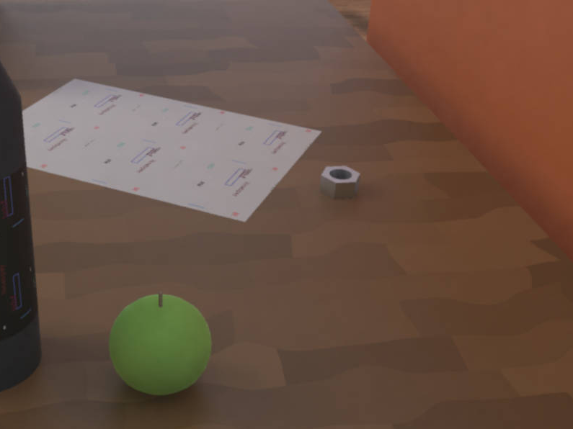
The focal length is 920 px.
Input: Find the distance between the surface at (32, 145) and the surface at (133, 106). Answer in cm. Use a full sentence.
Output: A string stretched from the surface at (32, 145) to the surface at (133, 106) would measure 13.8 centimetres.
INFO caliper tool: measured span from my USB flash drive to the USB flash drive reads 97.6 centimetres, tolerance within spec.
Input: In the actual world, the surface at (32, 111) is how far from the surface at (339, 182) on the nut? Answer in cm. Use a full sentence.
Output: As the crow flies, the surface at (339, 182) on the nut to the surface at (32, 111) is 34.8 centimetres.
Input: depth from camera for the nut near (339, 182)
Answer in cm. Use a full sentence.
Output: The range from the camera to the nut near (339, 182) is 83.3 centimetres.
